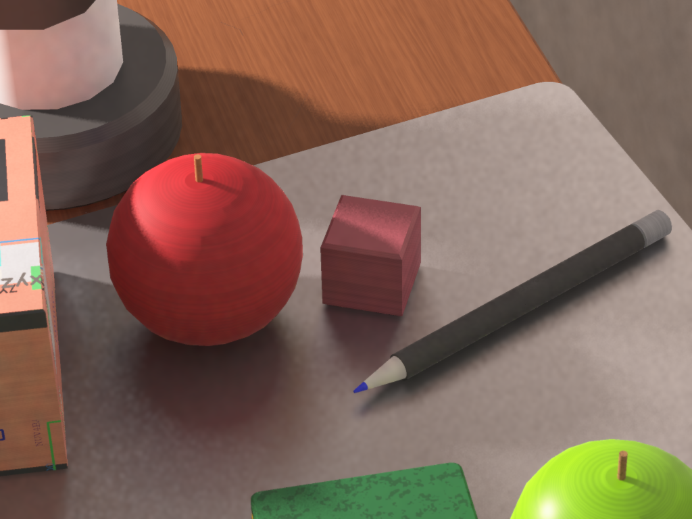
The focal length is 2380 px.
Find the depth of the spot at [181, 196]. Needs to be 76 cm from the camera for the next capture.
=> about 80.2 cm
